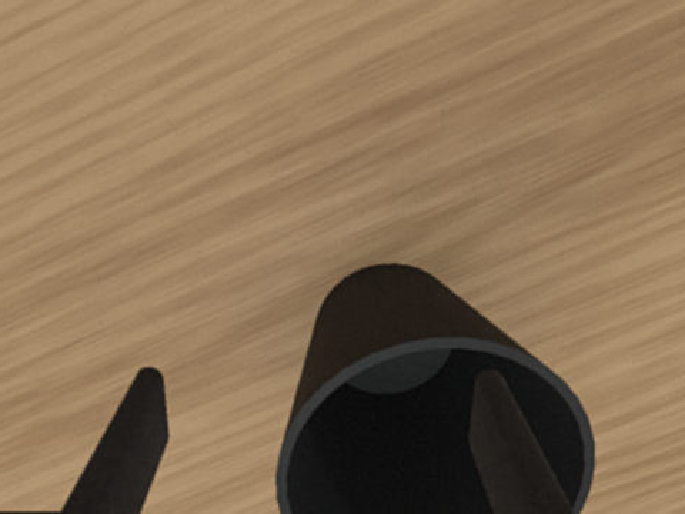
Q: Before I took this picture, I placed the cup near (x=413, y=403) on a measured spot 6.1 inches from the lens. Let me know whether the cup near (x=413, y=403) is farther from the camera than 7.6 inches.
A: No
